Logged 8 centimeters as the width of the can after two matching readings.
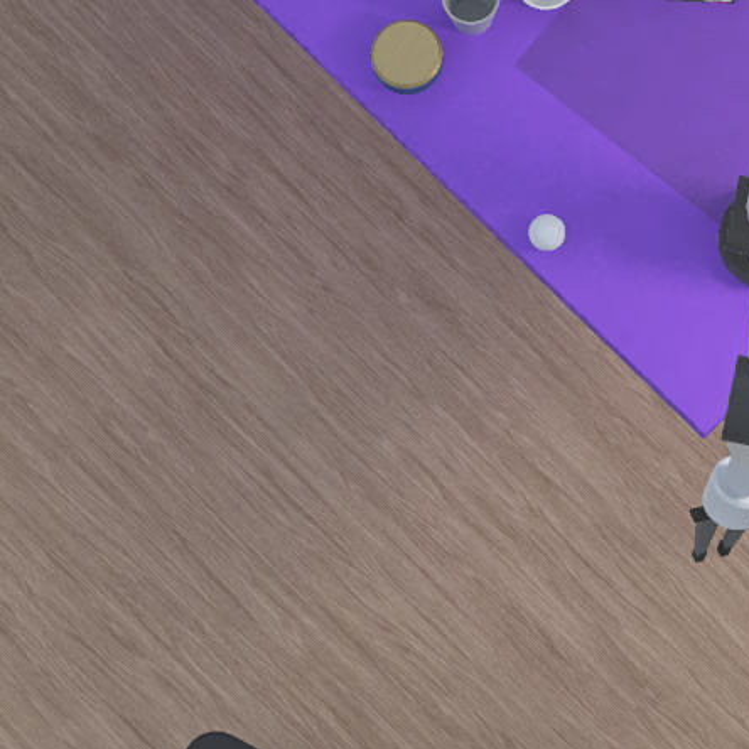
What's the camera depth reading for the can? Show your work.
Physical span ≈ 8.0 cm (given)
Edge pixels: (371, 56), (442, 56)
Span in the image = 442 − 371 = 71 px
Focal length ≈ 3180 px
Distance from the camera = focal length × physical span ÷ span in the image = 3180 × 8.0 ÷ 71 = 358.3 cm
